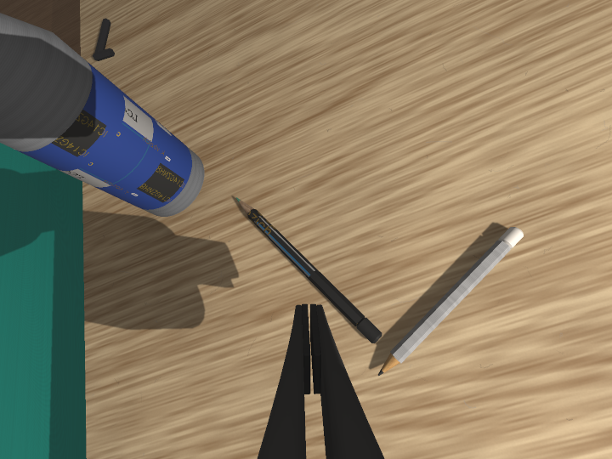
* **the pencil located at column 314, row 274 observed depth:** 0.18 metres
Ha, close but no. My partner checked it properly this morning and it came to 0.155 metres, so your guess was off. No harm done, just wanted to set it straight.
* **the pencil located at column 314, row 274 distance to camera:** 0.155 metres
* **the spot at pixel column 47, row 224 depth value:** 0.521 metres
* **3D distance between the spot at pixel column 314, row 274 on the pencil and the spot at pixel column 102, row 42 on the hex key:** 0.282 metres
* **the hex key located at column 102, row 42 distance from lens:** 0.274 metres
